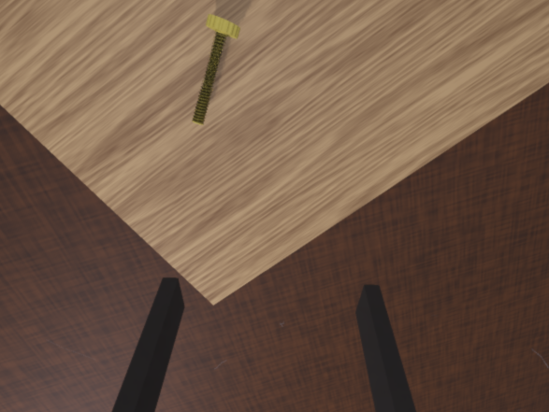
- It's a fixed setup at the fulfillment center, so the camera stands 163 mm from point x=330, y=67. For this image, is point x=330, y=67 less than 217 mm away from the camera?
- yes
